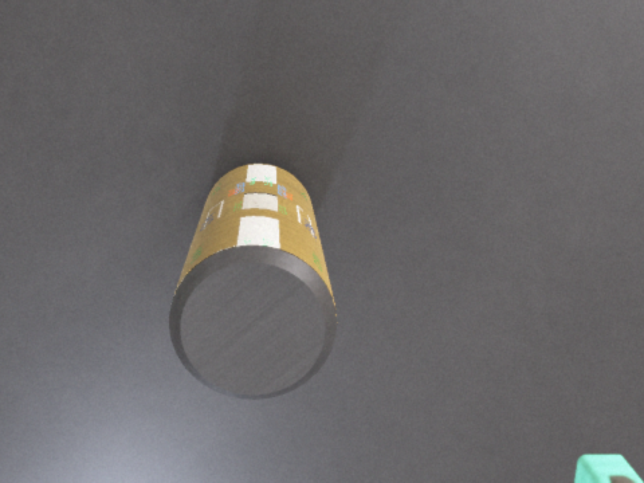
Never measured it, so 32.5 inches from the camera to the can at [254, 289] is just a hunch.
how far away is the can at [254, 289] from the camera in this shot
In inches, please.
8.3 inches
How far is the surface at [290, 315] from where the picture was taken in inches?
8.4 inches
